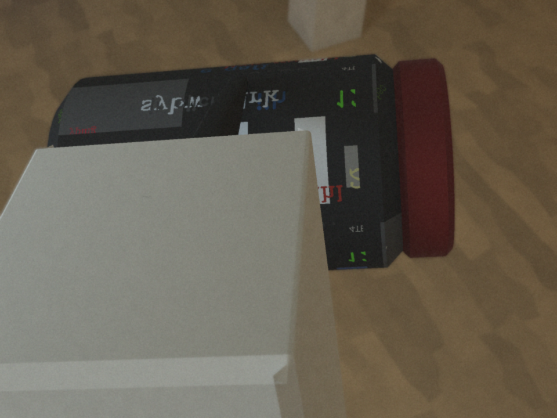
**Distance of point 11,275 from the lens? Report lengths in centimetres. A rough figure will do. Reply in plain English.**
Depth: 13 centimetres.

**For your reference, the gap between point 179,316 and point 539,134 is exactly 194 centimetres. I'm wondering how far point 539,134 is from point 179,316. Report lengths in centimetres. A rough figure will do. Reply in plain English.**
That's given as 194 centimetres.

